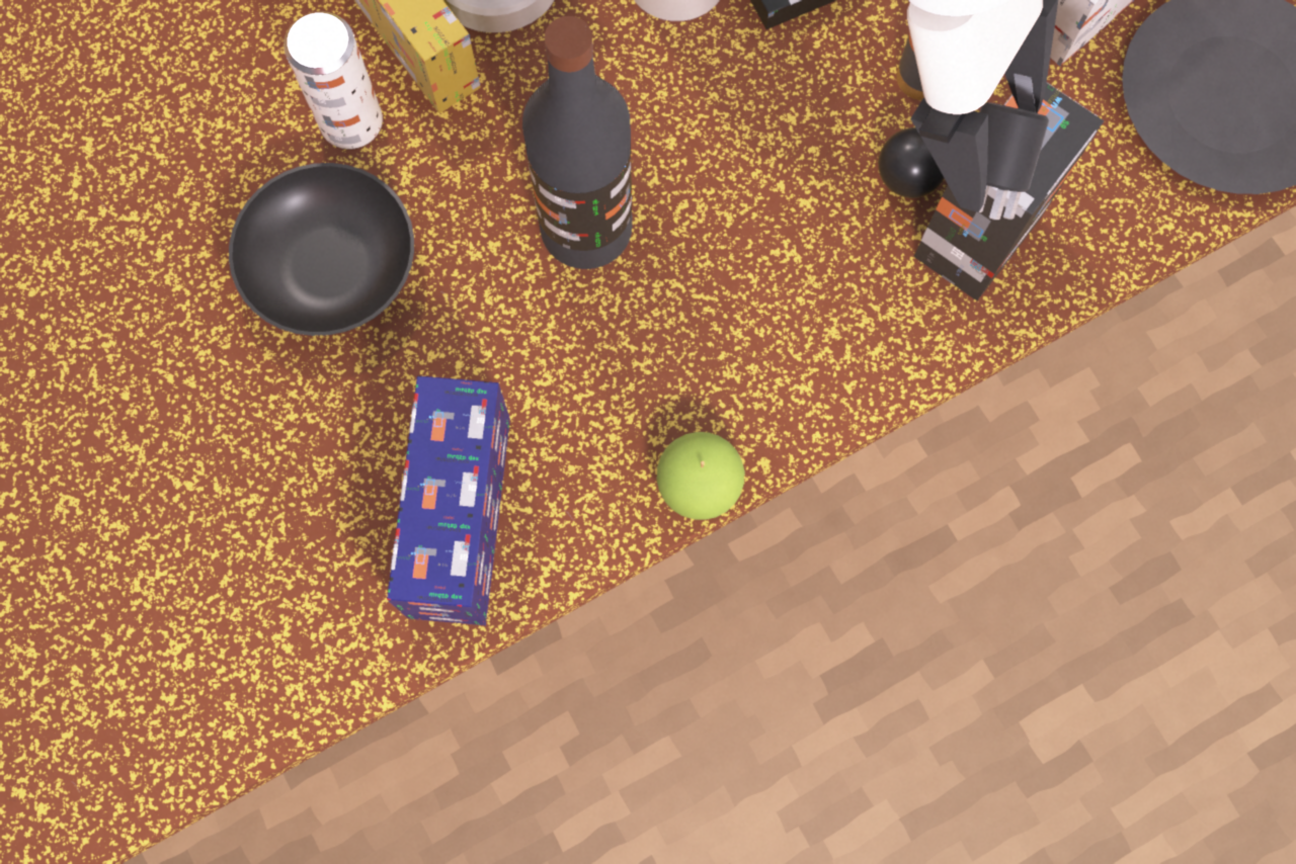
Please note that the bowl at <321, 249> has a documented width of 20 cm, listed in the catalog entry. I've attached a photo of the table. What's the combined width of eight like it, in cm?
That would be 160cm.
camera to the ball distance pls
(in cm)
160.4cm.
